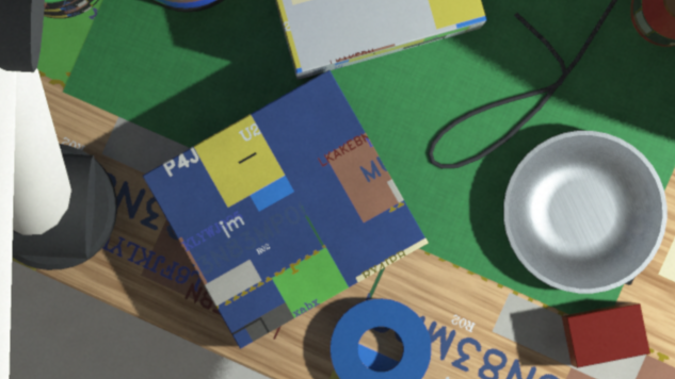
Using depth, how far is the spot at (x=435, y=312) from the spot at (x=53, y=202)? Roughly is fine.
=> About 0.3m, straight-line.
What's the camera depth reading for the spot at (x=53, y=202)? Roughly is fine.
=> 1.8m.
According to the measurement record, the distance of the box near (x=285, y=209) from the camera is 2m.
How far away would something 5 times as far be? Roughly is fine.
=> That comes to 10m.
